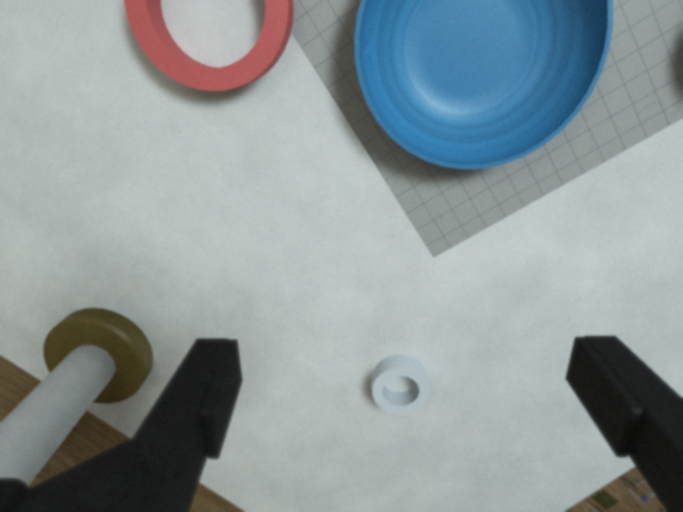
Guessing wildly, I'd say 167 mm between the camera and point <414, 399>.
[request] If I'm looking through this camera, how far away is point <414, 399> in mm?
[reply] 413
